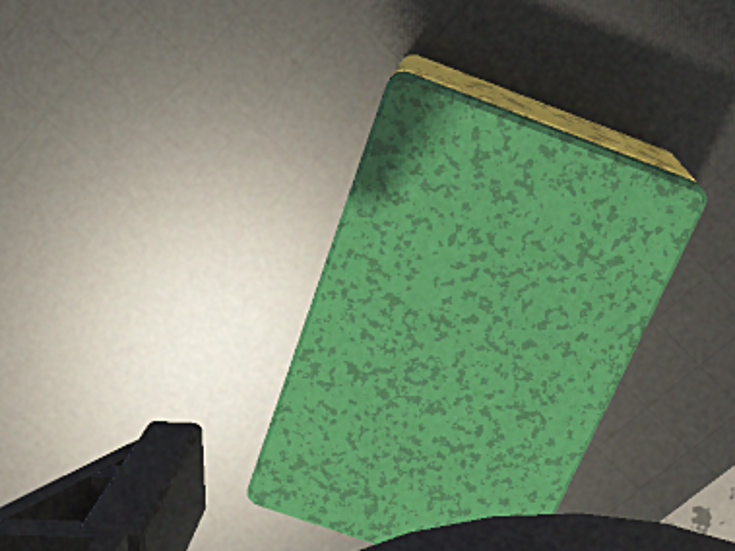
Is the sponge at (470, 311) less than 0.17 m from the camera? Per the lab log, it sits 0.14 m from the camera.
yep
